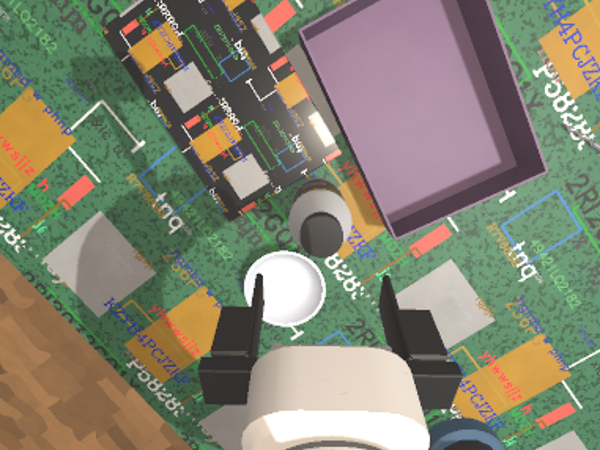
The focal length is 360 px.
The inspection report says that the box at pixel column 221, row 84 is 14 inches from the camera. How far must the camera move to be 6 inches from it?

8 inches

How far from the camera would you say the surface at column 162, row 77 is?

14 inches

